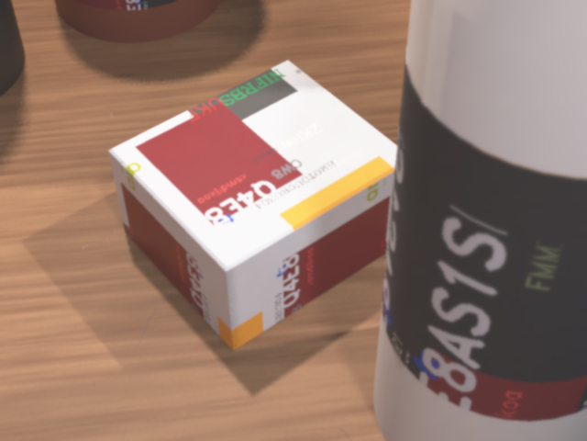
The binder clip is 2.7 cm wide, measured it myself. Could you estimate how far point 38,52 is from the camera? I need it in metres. 0.368 m
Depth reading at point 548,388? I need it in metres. 0.205 m
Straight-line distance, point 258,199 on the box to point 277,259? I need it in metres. 0.017 m
